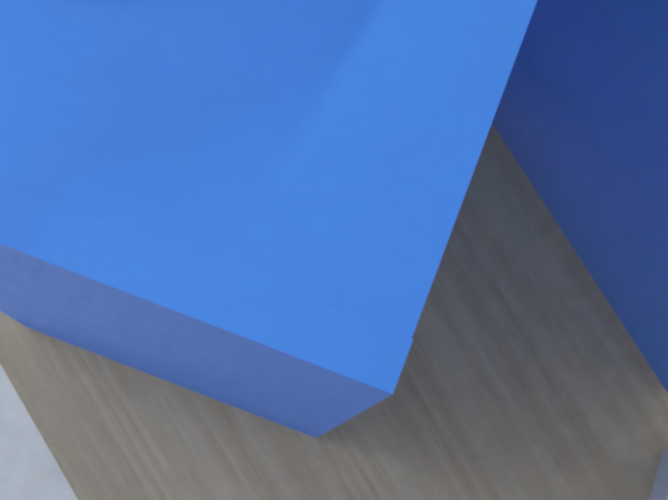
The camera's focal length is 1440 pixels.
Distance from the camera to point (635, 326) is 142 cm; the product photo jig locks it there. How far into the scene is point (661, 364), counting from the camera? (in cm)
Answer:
141 cm
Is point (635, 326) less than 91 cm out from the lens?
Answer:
no
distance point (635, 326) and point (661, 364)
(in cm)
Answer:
4 cm
